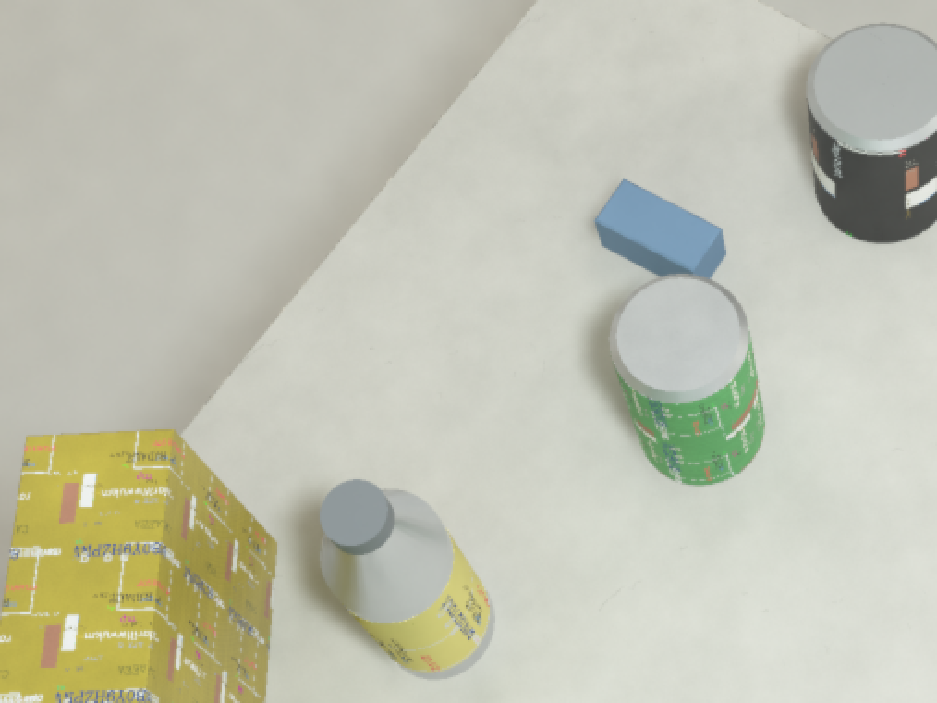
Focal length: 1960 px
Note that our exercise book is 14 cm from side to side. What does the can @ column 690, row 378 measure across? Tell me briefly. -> Probably around 6.2 cm.
